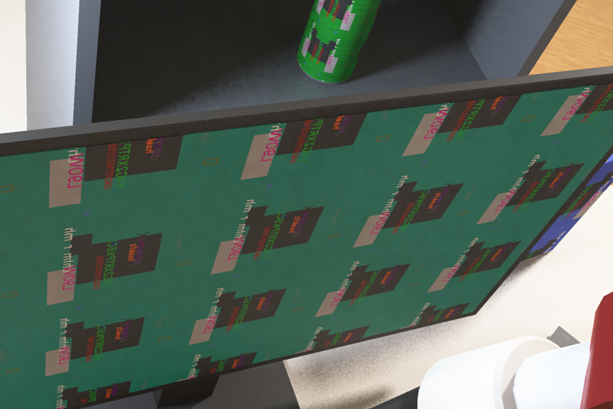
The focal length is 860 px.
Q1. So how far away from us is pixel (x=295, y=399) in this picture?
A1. 86.4 cm

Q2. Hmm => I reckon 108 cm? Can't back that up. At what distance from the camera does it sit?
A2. 86.4 cm

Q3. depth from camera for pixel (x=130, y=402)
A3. 82.1 cm

